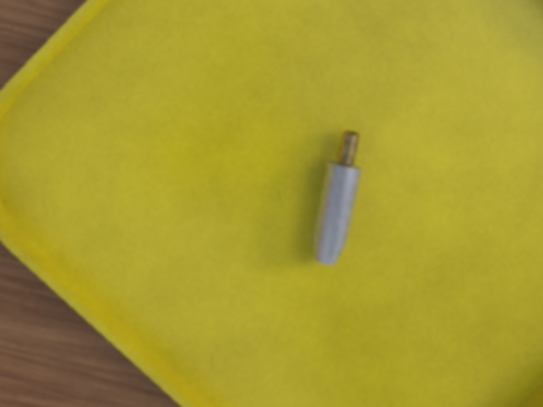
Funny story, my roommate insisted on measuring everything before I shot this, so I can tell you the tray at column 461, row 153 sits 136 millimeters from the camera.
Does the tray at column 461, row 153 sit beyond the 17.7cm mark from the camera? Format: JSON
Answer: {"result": false}
